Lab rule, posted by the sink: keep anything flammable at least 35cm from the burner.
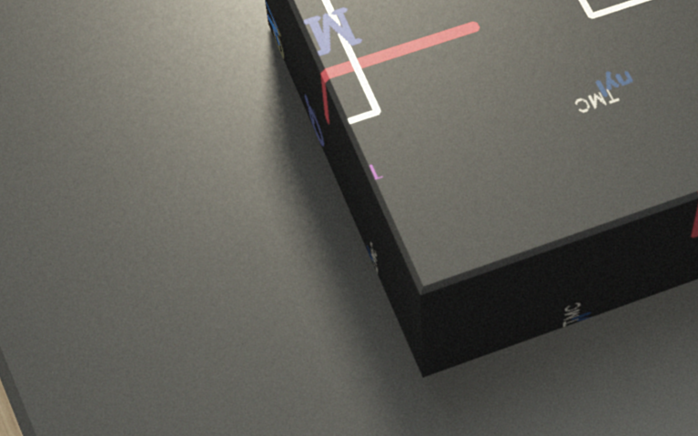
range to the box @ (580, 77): 27.3cm
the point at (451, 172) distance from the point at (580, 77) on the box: 2.7cm
